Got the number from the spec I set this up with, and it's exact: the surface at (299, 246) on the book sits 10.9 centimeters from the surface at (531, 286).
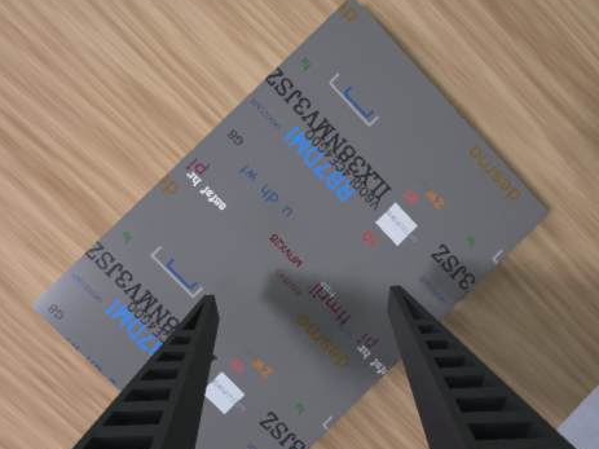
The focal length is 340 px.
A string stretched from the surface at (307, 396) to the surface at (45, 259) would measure 12.6 centimeters.
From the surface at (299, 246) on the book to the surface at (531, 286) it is 10.9 centimeters.
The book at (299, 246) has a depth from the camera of 14 centimeters.
